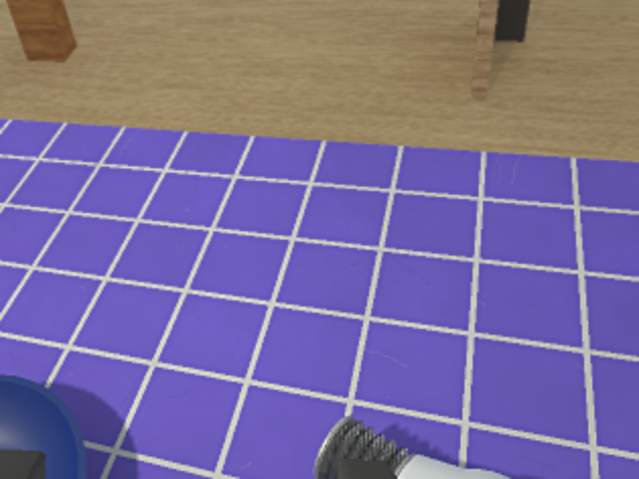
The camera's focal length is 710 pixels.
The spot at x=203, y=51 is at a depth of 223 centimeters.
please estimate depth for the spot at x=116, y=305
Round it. Roughly 33 centimeters
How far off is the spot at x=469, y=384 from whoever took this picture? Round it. Roughly 30 centimeters
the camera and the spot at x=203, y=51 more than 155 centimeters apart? Yes
